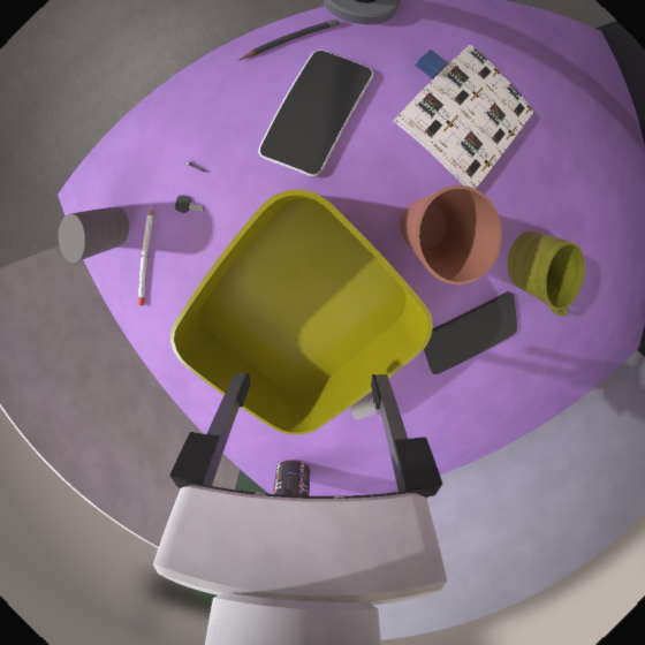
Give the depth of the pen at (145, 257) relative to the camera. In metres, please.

That's 0.278 m.

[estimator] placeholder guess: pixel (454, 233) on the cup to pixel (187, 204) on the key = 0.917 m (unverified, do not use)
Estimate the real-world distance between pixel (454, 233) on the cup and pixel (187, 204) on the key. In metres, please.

It's about 0.307 m.

